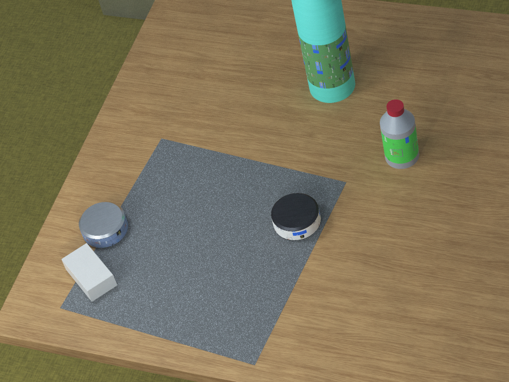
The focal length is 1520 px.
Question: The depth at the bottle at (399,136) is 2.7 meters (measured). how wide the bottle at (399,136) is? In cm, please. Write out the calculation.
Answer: Depth ≈ 270.0 cm (from the question)
Endpoints: (382, 136), (416, 131)
Span in the image = √((416 - 382)² + (136 - 131)²) = 34 px
Physical span = depth · span in the image / focal length = 270.0 · 34 / 1520 = 6.0 cm
